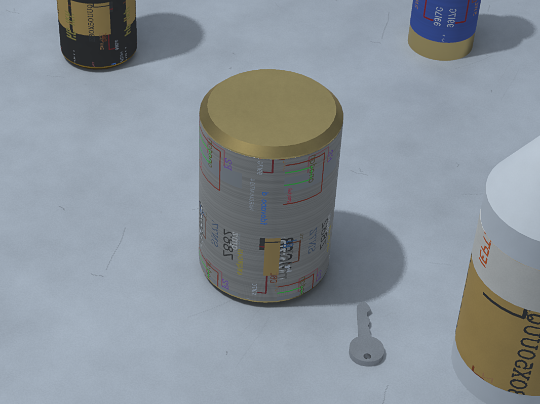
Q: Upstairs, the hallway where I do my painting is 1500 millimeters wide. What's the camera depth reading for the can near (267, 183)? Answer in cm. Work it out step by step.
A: Physical size ≈ 12.6 cm
Opposite edges: (270, 302), (271, 69)
Size in pixels = sqrt((271 - 270)^2 + (302 - 69)^2) = 233 px
Focal length ≈ 1230 px
Distance = focal length * physical size / size in pixels = 1230 * 12.6 / 233 = 66.5 cm
